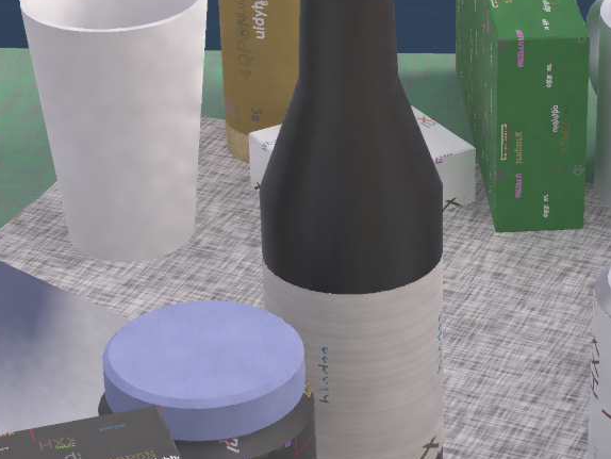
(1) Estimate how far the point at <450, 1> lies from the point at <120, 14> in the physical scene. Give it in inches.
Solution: 15.3 inches
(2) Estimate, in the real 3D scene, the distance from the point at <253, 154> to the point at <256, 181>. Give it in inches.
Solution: 0.5 inches
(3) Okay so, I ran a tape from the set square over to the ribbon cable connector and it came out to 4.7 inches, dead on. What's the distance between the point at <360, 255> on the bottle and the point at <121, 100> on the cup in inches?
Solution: 9.8 inches
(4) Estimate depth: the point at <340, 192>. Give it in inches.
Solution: 27.3 inches
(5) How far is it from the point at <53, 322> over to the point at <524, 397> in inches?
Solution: 7.6 inches
